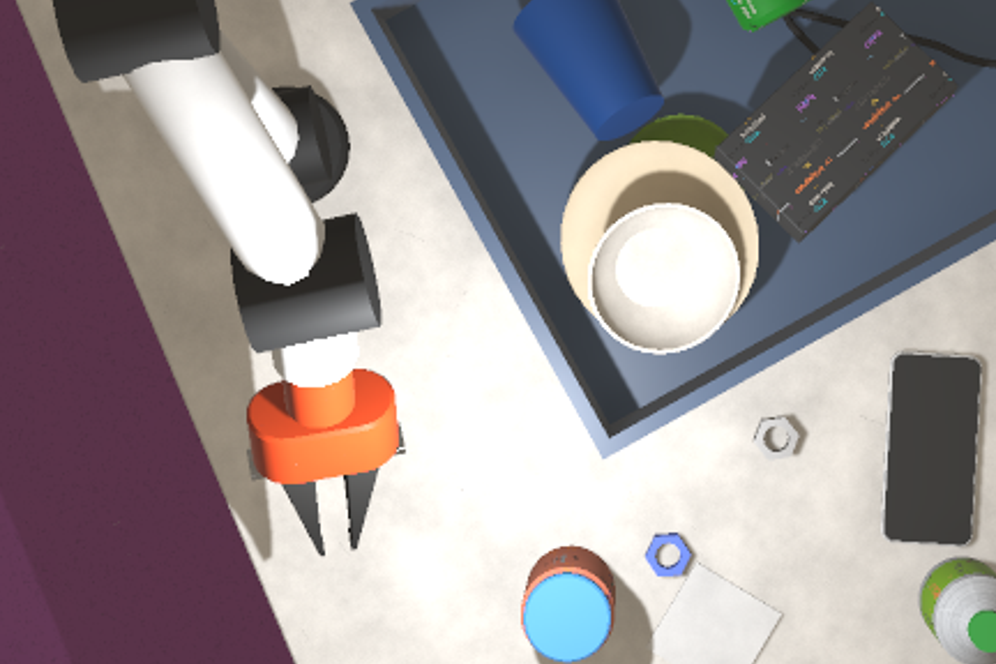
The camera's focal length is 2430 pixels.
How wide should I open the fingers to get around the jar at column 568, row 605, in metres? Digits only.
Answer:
0.07
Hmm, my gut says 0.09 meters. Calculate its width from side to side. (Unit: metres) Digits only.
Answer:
0.07
